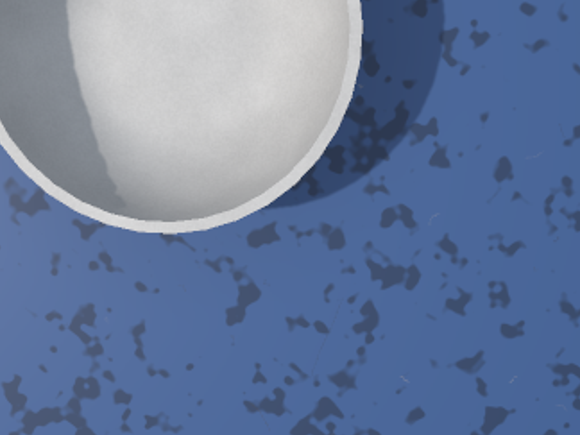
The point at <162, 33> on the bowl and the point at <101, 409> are 11.2cm apart.
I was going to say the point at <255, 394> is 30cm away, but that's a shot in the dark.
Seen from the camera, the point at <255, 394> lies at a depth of 27.3cm.
